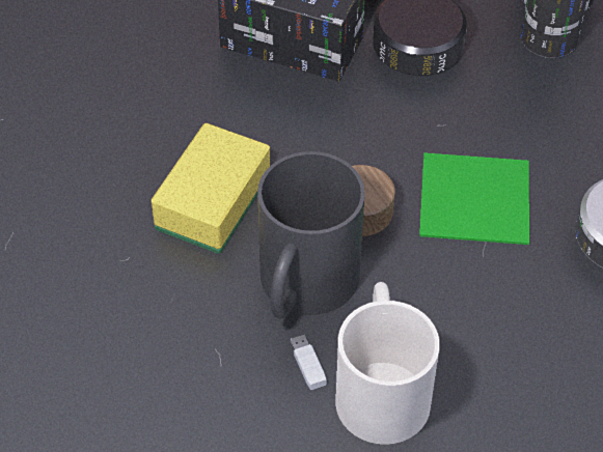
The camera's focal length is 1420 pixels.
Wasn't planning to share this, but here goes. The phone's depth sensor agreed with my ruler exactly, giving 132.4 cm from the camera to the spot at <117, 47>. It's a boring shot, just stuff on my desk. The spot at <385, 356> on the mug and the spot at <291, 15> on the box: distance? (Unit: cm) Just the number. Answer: 33.7
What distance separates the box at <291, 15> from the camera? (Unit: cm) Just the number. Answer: 125.5
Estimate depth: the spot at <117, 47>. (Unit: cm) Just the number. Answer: 132.4
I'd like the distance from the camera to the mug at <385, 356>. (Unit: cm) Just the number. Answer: 109.7
